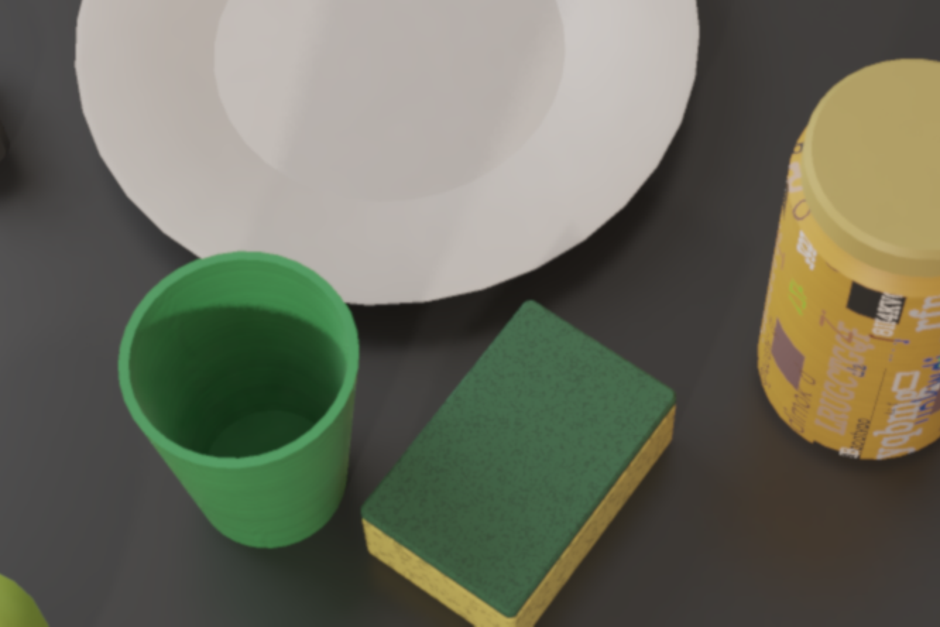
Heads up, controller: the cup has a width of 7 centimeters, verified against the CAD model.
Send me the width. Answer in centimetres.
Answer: 7 cm
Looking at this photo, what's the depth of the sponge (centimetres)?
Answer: 75.8 cm
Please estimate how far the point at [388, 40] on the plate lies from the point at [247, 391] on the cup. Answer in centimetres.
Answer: 15.8 cm
